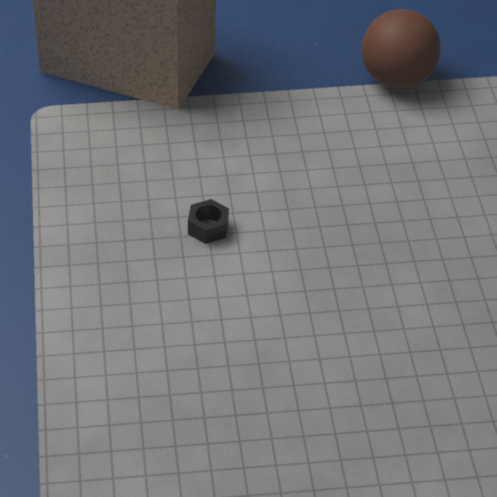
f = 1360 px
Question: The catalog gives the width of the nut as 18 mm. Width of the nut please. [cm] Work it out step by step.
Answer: Real size = 1.8 cm (as stated)
Answer: 1.8 cm
